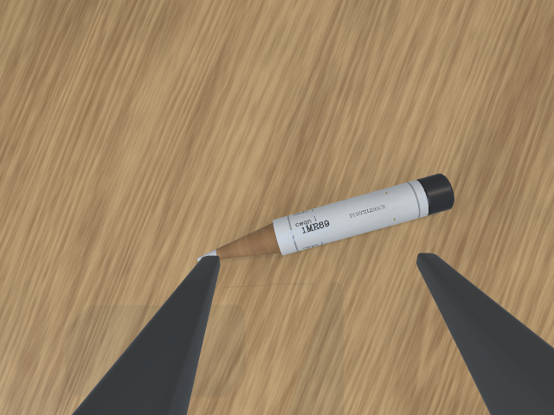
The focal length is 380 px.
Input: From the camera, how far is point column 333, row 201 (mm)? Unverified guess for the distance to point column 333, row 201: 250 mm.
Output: 191
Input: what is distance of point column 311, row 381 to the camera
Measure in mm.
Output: 185
